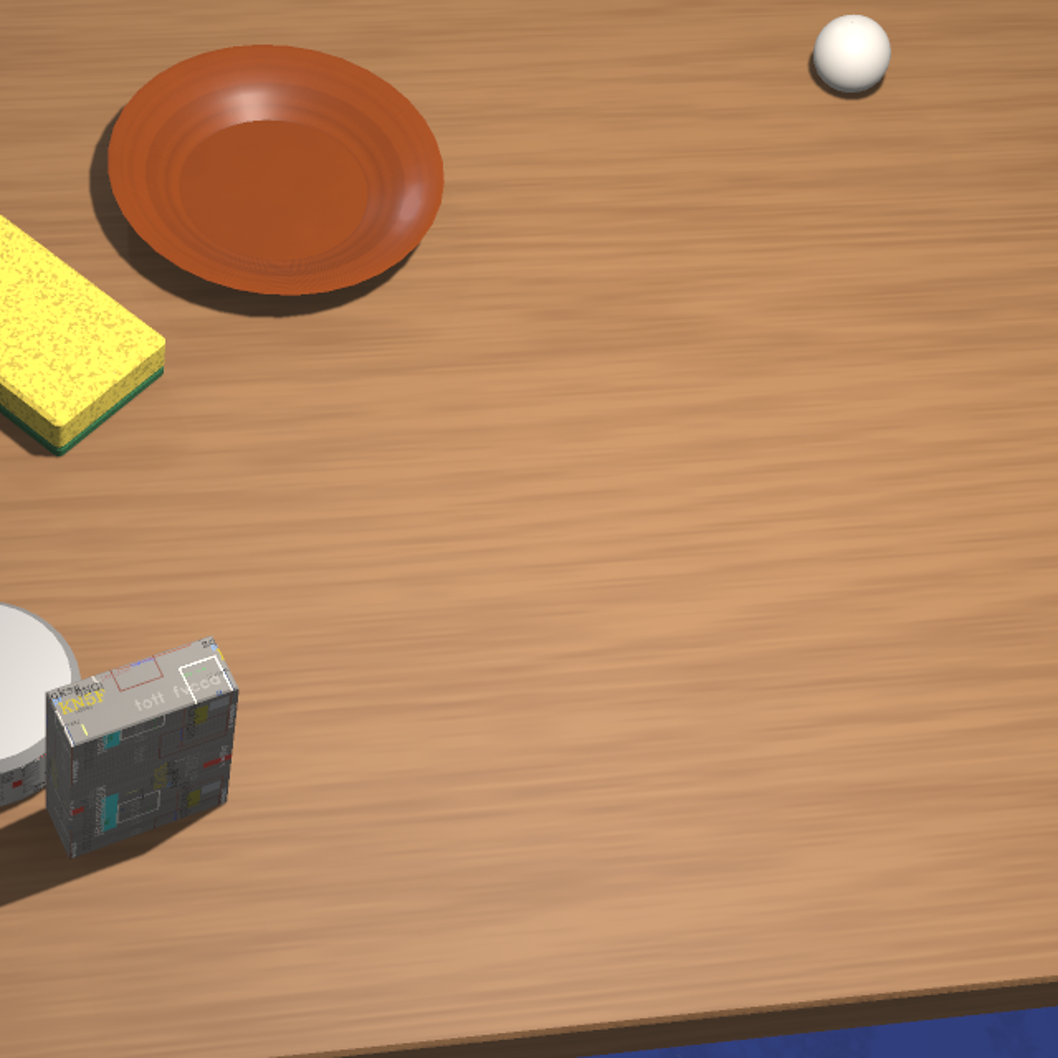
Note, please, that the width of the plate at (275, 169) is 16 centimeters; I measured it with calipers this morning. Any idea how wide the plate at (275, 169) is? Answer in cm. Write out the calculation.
Actual span ≈ 16.0 cm (as stated)
So the width is 16.0 cm.
